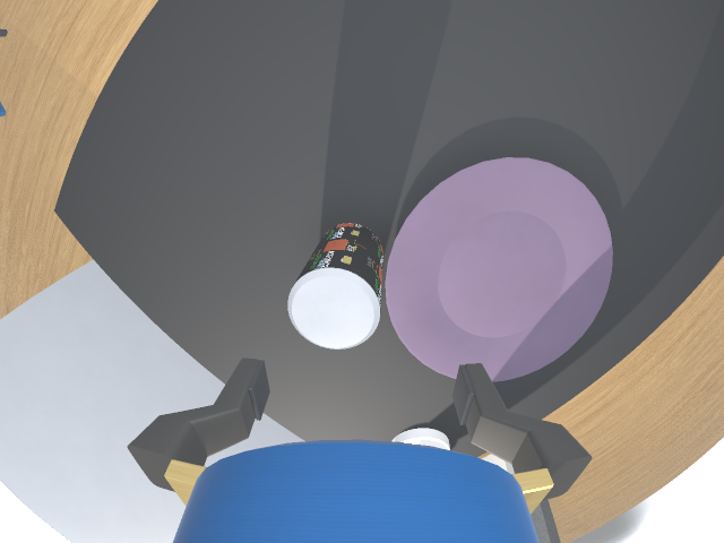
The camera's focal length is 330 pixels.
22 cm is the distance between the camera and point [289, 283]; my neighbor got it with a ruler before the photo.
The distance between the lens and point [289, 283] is 22 cm.
